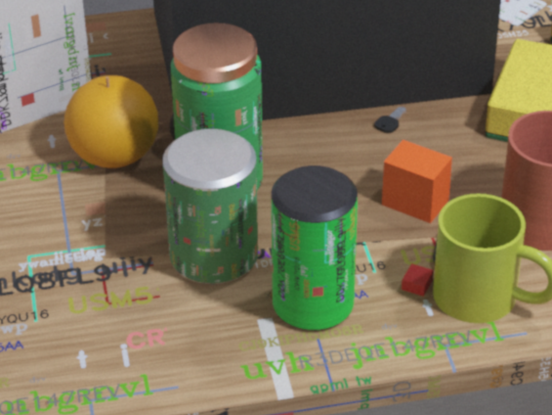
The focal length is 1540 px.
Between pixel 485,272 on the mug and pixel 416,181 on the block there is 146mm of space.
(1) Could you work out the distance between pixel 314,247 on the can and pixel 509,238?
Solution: 188mm
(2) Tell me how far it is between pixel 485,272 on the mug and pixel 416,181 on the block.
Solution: 146mm
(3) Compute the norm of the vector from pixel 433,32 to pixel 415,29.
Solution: 19mm
